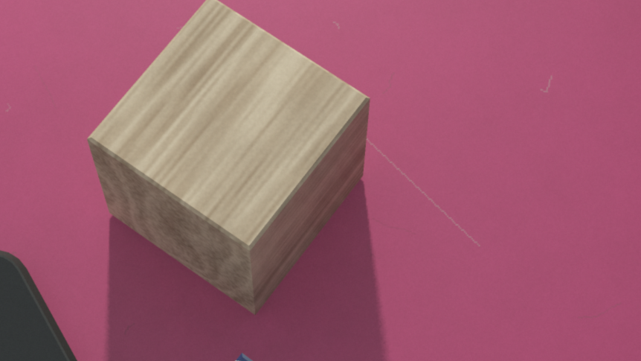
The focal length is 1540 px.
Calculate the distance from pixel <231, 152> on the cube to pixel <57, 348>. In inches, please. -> around 2.5 inches
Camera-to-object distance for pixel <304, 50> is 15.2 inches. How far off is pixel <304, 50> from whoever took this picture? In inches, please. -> 15.2 inches
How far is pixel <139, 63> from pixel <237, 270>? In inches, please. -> around 2.9 inches
